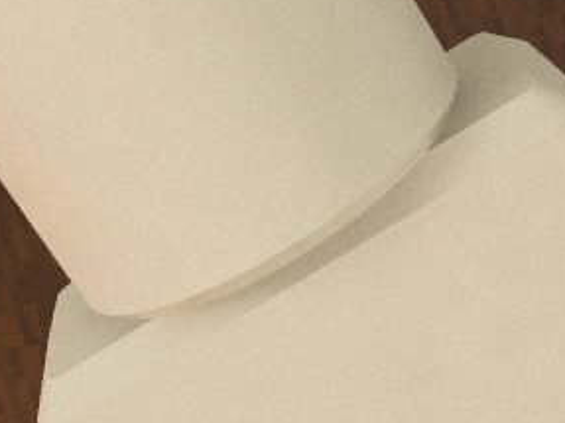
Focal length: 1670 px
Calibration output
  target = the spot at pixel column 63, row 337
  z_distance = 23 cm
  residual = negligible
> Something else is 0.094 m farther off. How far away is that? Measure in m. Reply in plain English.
Going by the figure you gave, it's 0.324 m.
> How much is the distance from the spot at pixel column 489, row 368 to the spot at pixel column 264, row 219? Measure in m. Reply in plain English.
Straight line: 0.039 m.
